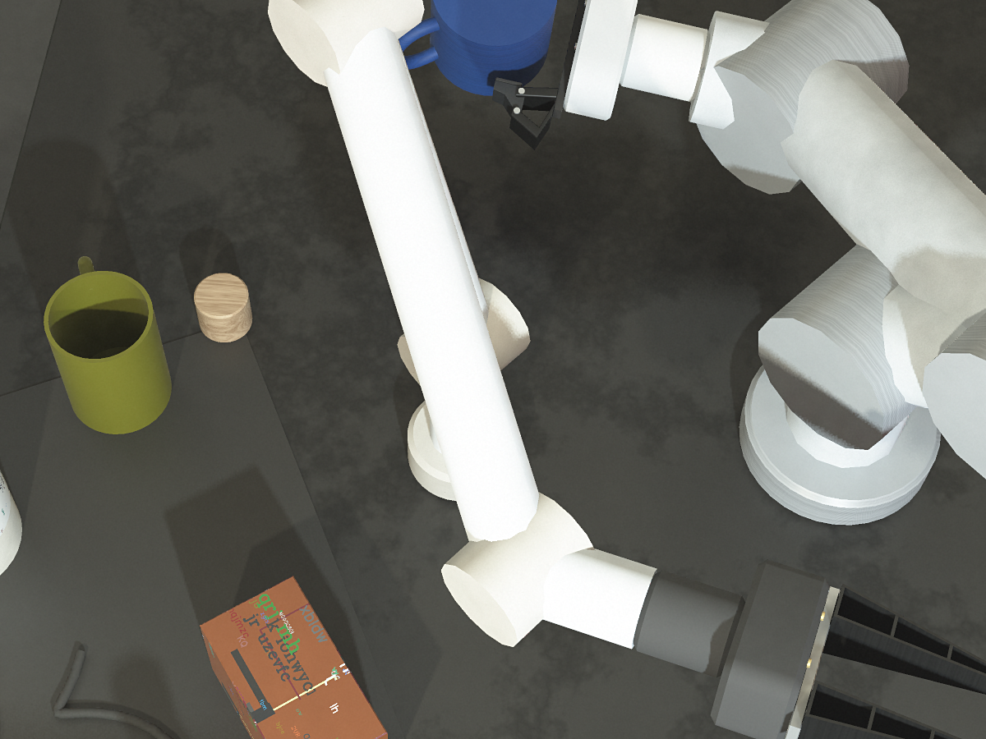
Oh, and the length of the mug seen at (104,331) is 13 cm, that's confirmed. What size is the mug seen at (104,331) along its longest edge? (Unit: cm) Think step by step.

Actual size = 13.0 cm (as stated)
Answer: 13.0 cm
